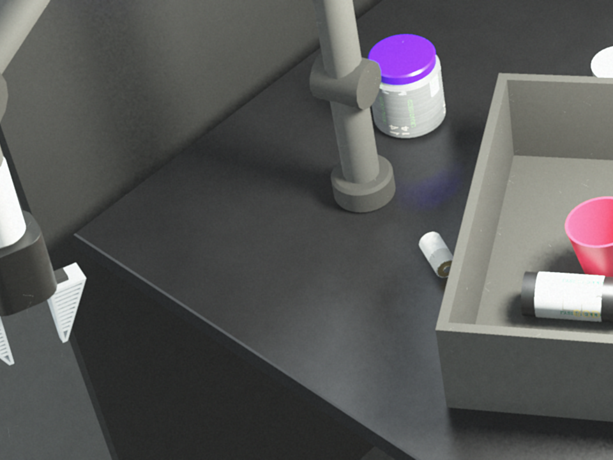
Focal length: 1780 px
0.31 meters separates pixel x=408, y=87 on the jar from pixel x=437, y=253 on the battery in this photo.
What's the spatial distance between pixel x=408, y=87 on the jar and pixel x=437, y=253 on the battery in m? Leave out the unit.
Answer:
0.31
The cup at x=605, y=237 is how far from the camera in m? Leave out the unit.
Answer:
2.58
